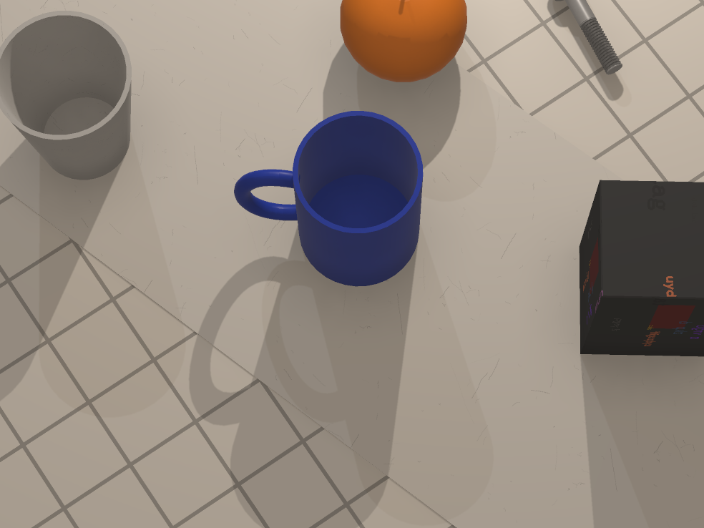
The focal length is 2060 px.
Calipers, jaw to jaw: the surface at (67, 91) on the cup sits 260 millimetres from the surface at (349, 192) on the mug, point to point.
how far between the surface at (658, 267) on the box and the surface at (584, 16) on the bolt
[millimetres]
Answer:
~316 millimetres.
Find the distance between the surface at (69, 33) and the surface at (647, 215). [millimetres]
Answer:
~500 millimetres.
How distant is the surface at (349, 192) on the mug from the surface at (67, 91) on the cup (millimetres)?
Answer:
260 millimetres.
